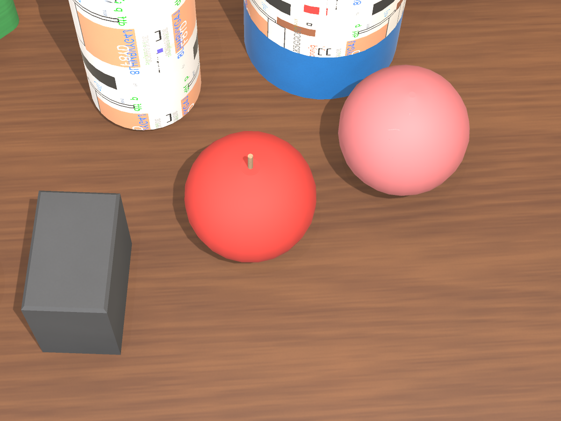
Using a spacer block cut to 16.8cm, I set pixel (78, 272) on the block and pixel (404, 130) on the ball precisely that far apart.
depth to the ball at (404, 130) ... 51.6cm
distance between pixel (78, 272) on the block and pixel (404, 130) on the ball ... 16.8cm
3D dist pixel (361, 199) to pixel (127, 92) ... 13.4cm
